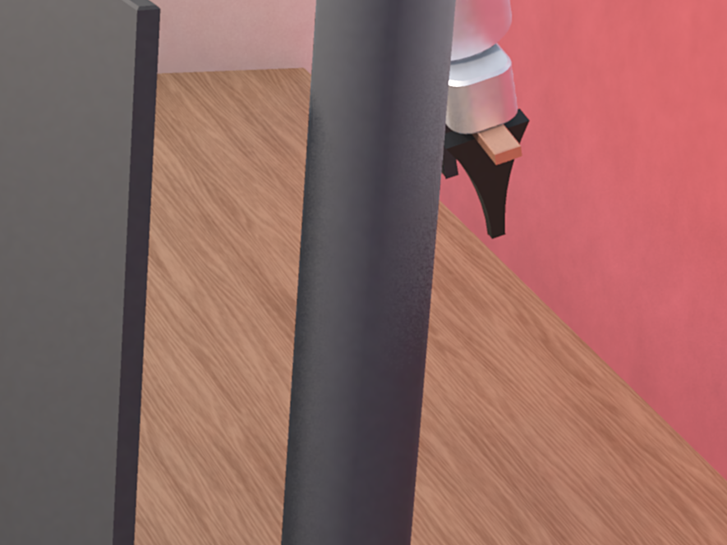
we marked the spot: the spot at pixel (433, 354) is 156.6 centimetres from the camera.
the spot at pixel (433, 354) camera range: 156.6 centimetres
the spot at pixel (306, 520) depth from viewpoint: 85.6 centimetres
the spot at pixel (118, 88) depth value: 81.6 centimetres
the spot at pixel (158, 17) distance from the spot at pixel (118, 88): 2.5 centimetres
